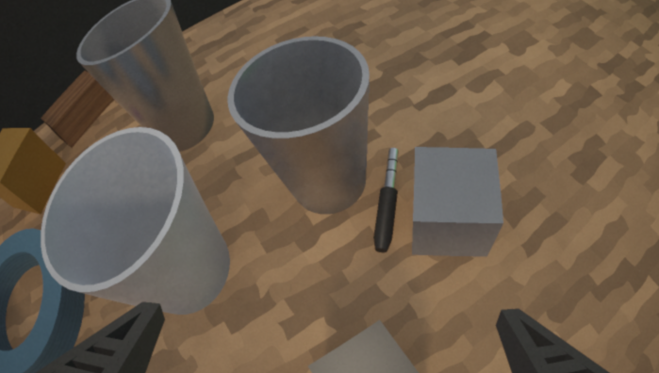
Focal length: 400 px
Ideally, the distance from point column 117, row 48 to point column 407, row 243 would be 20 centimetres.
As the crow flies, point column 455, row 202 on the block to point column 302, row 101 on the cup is 10 centimetres.
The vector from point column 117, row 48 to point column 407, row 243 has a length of 23 centimetres.
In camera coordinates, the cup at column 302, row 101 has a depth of 22 centimetres.
